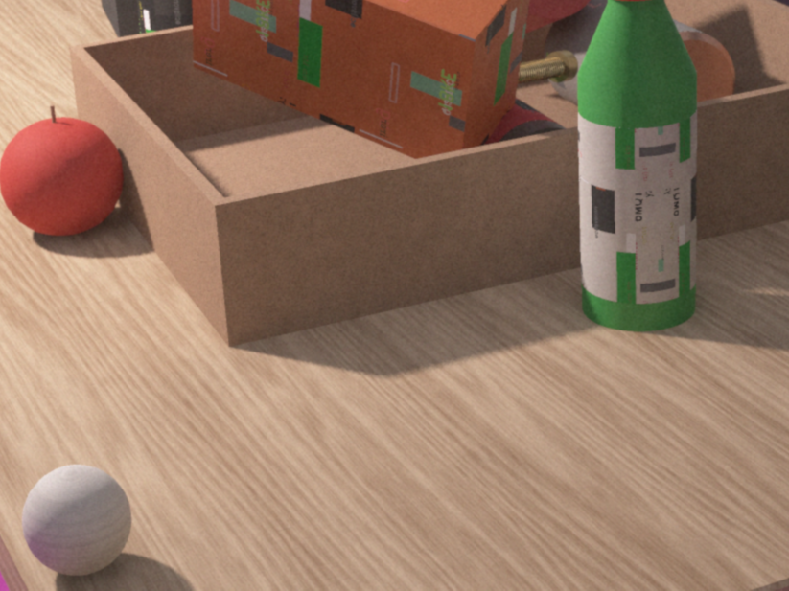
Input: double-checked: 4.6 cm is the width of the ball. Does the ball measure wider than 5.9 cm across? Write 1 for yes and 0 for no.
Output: 0
